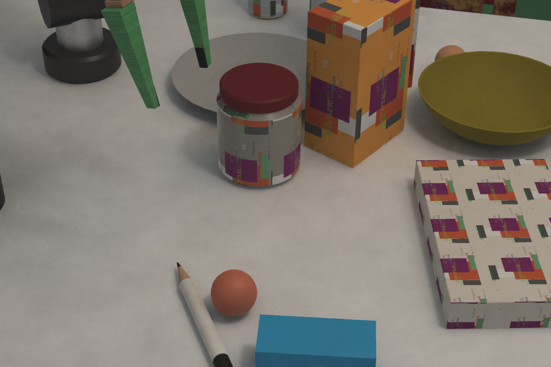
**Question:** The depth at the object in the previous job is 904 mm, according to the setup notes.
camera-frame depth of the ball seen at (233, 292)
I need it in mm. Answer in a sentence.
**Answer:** In camera coordinates, the ball seen at (233, 292) has a depth of 856 mm.

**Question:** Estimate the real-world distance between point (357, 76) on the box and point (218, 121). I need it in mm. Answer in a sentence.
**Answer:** Measured point to point, point (357, 76) on the box and point (218, 121) are 147 mm apart.

